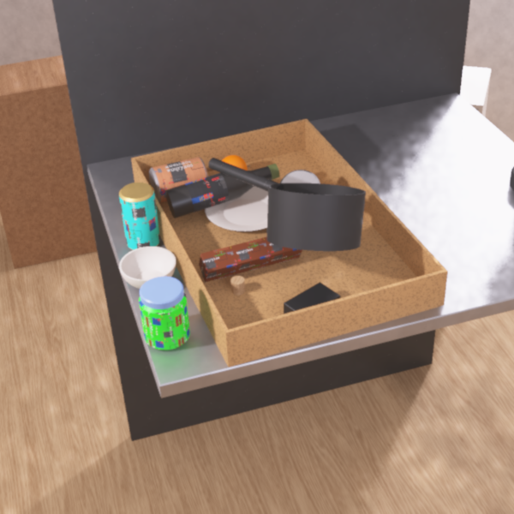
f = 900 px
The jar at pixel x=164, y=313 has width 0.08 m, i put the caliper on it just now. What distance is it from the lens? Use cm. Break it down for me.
Physical size ≈ 8.0 cm, as given
Edge pixels: (141, 315), (187, 310)
Apparent size = √((187 − 141)² + (315 − 310)²) = 46 px
Depth = focal length × physical size / apparent size = 900 × 8.0 / 46 = 156.5 cm
